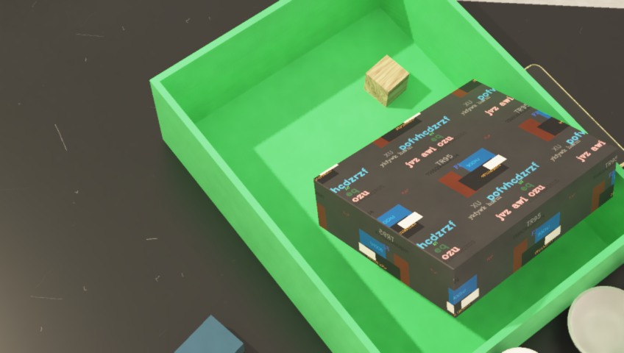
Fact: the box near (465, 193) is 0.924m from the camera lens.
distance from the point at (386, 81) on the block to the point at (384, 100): 0.024m
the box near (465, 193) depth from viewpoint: 0.924m
